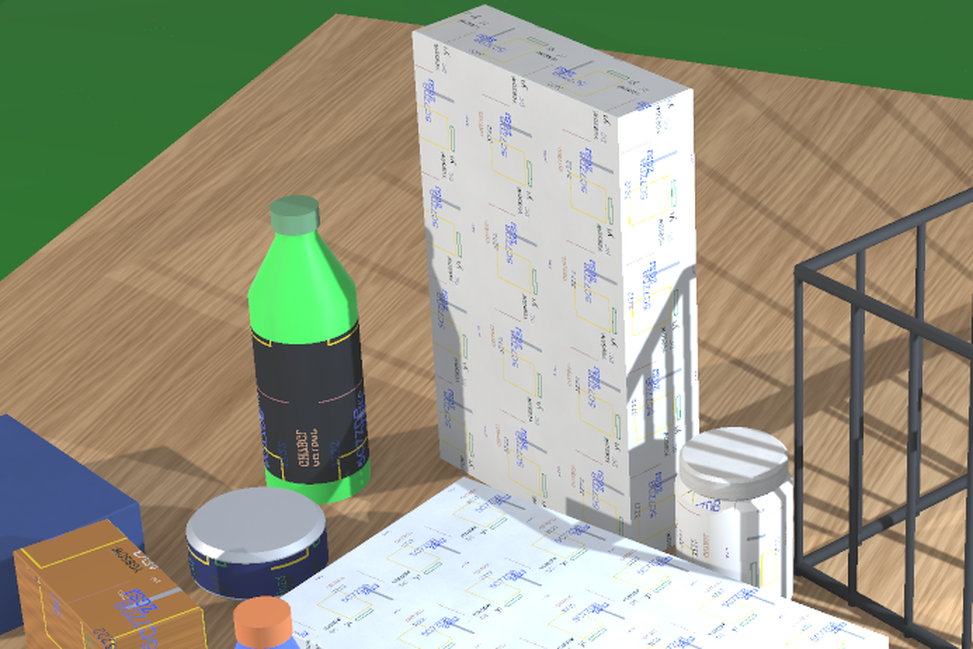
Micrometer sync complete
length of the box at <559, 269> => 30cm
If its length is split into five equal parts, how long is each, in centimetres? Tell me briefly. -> That would be 6cm.
